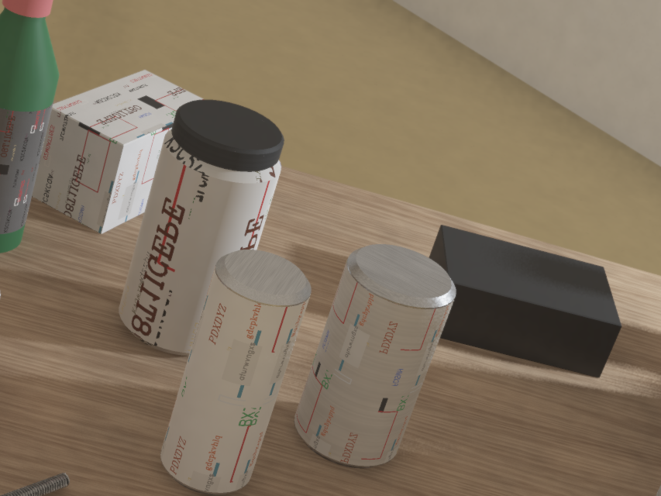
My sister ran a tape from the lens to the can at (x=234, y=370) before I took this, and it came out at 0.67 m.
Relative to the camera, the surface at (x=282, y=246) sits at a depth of 0.916 m.
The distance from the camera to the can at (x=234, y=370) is 0.67 m.
